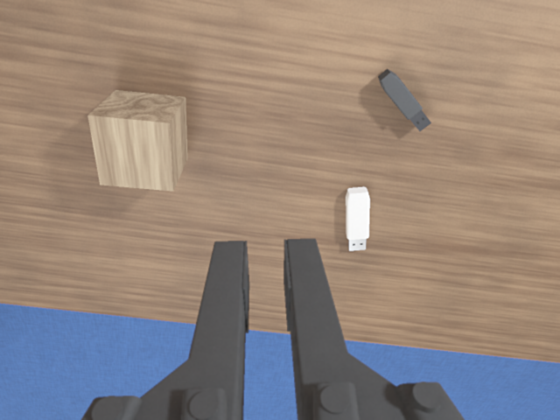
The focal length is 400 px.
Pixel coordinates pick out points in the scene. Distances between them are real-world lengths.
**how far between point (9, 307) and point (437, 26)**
~1850 mm

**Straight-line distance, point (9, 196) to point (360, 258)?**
About 253 mm apart.

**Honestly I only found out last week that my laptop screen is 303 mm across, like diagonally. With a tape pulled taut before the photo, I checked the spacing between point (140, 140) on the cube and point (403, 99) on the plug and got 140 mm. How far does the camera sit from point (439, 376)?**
The depth is 1774 mm.

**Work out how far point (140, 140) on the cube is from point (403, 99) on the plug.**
Based on your figure, 140 mm.

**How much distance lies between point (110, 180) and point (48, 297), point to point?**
Straight line: 167 mm.

